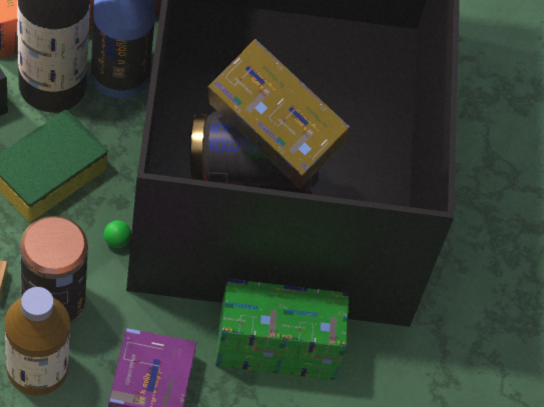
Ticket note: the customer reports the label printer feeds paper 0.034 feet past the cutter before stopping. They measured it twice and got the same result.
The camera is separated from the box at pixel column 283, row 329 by 5.5 feet.
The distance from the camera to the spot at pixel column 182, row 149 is 6.1 feet.
